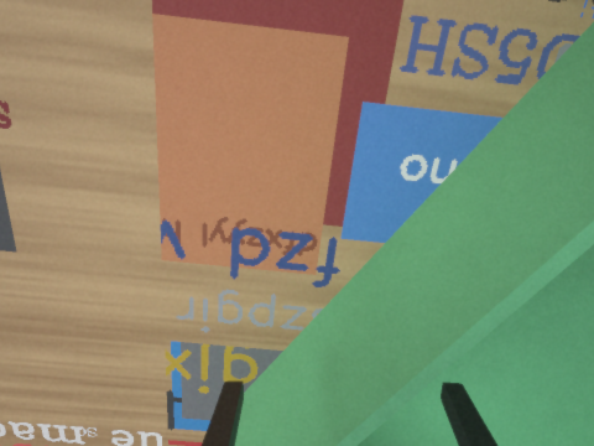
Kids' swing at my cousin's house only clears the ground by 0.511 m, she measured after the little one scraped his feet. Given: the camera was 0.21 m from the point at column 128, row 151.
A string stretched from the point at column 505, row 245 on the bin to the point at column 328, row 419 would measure 0.102 m.
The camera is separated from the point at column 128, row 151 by 0.21 m.
